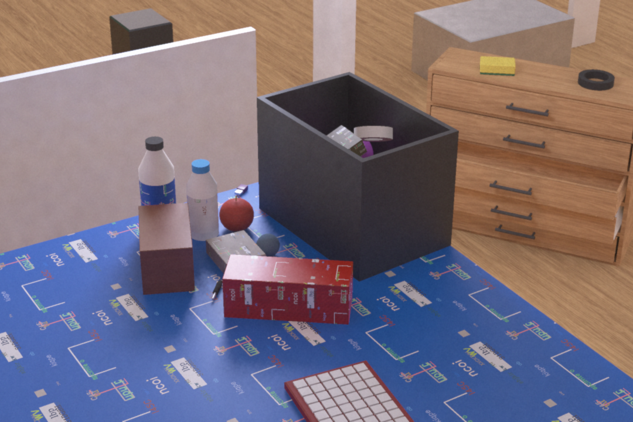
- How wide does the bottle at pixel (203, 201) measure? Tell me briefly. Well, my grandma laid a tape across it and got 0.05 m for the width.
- No need to estimate: it's 0.05 m.
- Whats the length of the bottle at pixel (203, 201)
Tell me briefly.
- 0.14 m.
